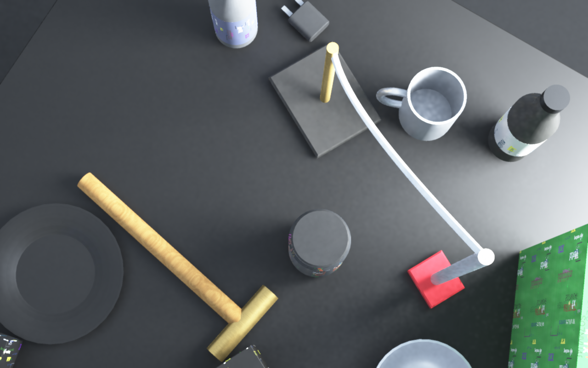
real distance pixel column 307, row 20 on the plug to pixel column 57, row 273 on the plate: 18.9 inches
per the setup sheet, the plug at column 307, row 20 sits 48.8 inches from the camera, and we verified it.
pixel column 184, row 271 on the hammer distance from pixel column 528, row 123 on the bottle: 17.5 inches
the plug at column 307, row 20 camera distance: 48.8 inches
